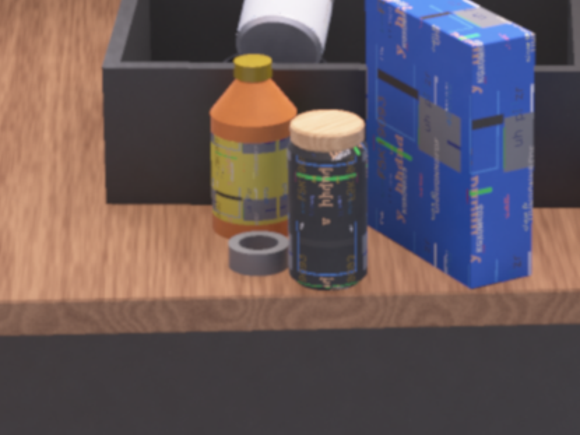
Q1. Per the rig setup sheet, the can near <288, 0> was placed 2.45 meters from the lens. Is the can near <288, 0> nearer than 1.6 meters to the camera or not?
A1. No

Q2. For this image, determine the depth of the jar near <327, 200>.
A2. Roughly 2.25 meters

